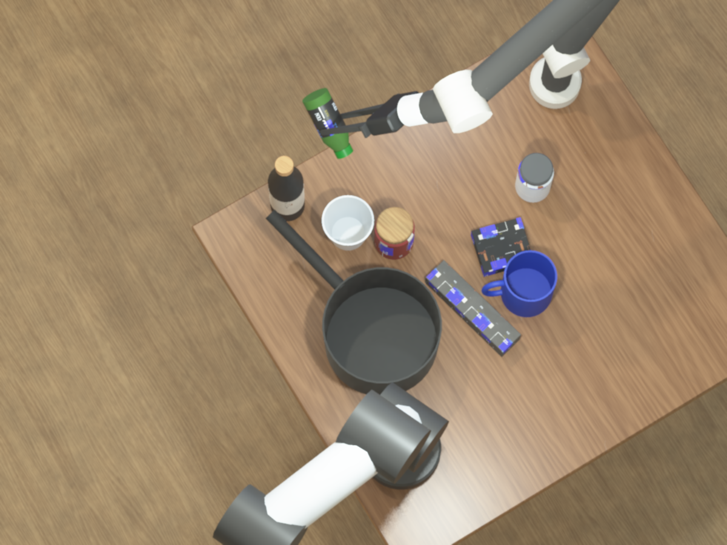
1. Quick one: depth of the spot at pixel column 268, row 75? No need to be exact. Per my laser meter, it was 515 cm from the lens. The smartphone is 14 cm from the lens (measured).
515 cm
